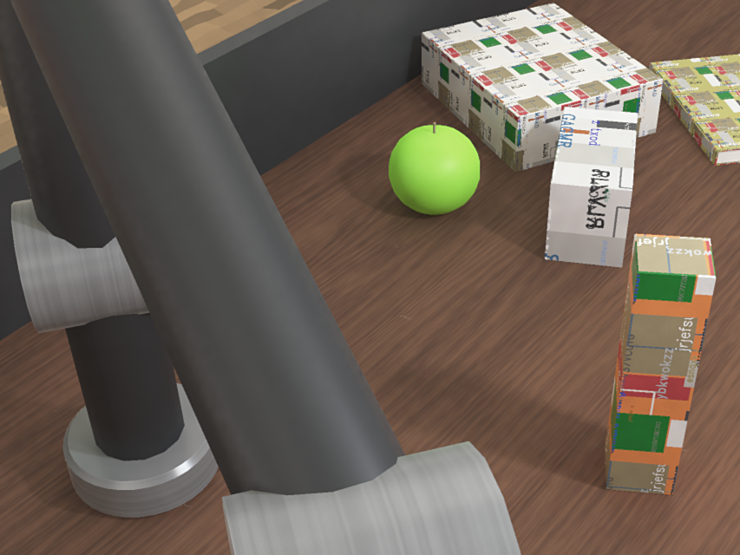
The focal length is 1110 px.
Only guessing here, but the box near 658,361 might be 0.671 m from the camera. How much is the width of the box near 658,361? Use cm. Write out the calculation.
Depth ≈ 68.5 cm
Endpoints: (618, 358), (697, 369)
Size in pixels = √((697 − 618)² + (369 − 358)²) = 80 px
Physical size = depth × size in pixels / focal length = 68.5 × 80 / 1110 = 4.9 cm
